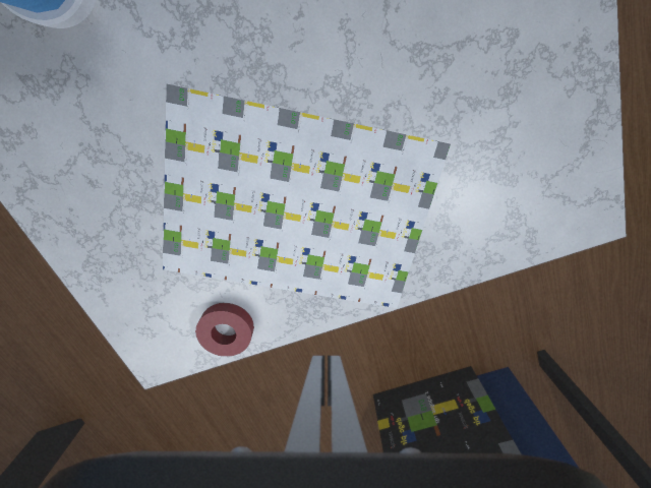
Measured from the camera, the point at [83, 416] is 1.76 meters away.
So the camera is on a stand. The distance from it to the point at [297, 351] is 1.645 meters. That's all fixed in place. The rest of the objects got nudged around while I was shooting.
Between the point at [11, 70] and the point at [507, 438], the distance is 1.69 meters.
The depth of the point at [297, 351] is 1.645 meters.
